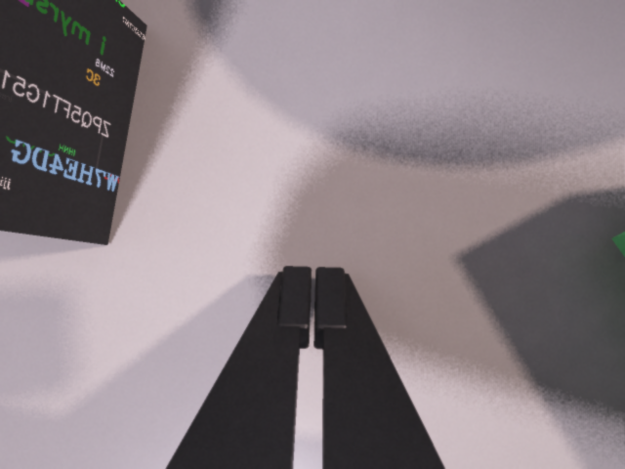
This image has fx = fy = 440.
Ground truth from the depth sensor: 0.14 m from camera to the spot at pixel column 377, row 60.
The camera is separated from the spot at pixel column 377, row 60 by 0.14 m.
